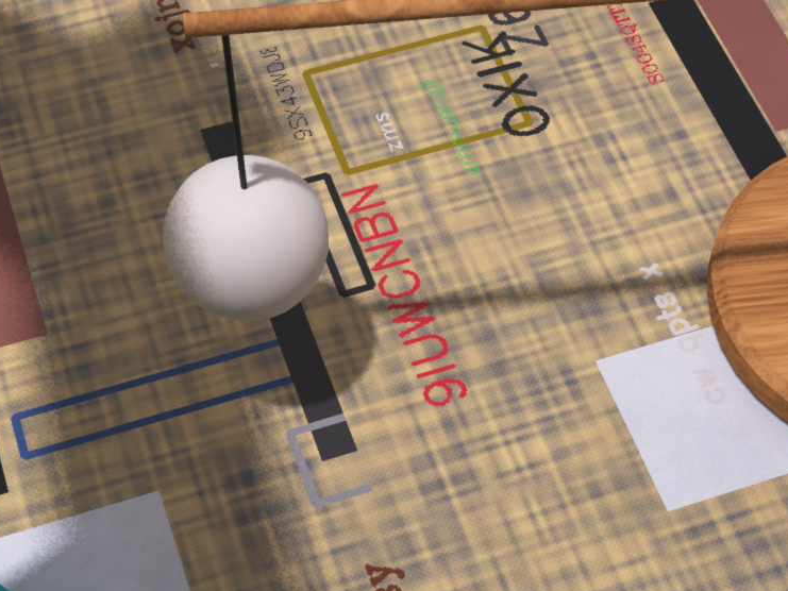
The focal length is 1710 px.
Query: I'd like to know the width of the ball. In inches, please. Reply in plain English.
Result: Approximately 1.5 inches.
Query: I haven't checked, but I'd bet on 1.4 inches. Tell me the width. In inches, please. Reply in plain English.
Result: 1.5 inches
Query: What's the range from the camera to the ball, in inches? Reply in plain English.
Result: Around 15.4 inches.
